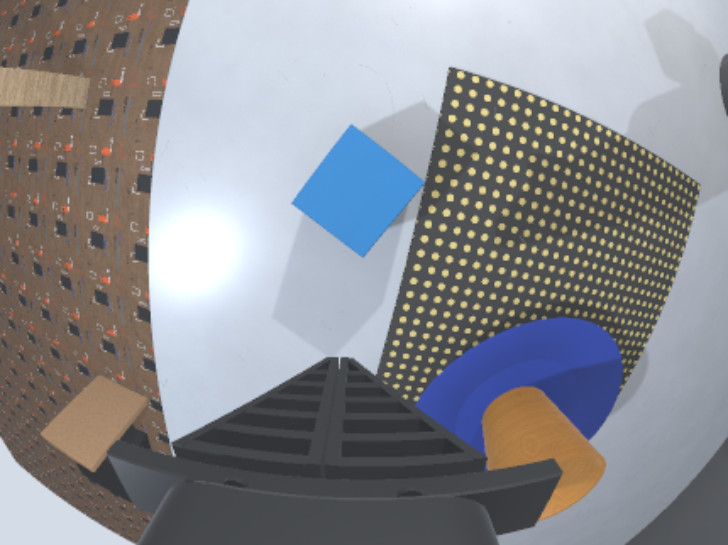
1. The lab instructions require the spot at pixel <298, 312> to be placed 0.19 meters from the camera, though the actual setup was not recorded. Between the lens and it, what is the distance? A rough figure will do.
0.23 meters
